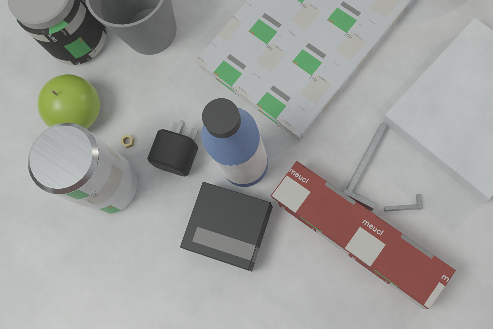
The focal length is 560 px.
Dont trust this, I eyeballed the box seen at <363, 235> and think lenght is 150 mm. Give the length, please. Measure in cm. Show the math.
Depth ≈ 53.1 cm
Edge pixels: (281, 180), (441, 291)
Apparent size = √((441 - 281)² + (291 - 180)²) = 195 px
Real size = depth × apparent size / focal length = 53.1 × 195 / 560 = 18.5 cm
